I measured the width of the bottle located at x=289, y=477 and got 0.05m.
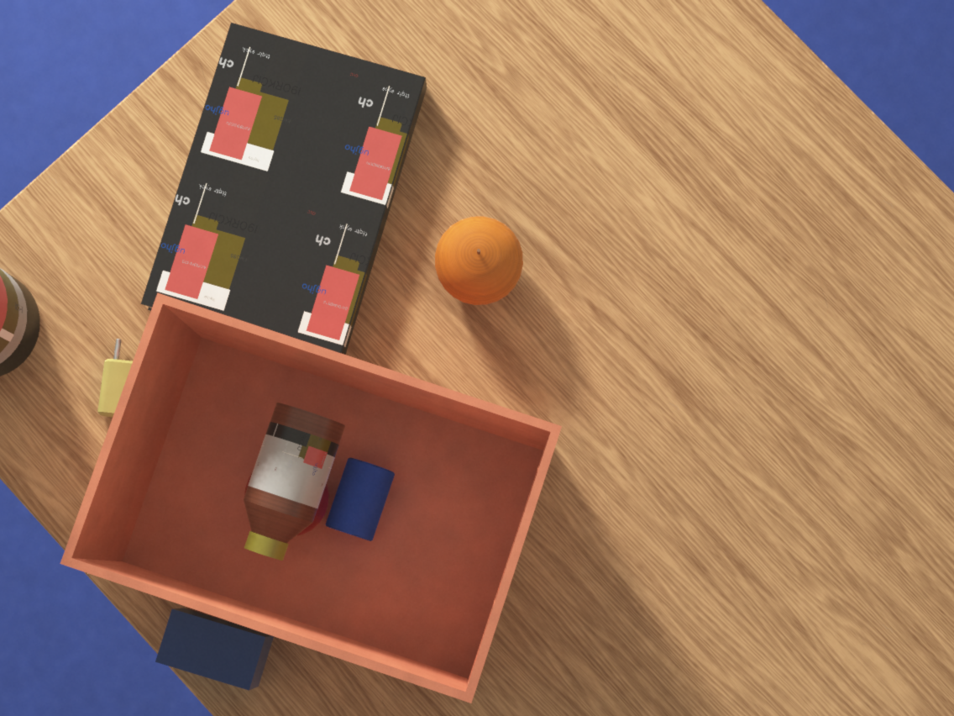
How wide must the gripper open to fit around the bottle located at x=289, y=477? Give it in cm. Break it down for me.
Actual size ~ 5.0 cm (given)
There's nothing to calculate: the width is 5.0 cm.
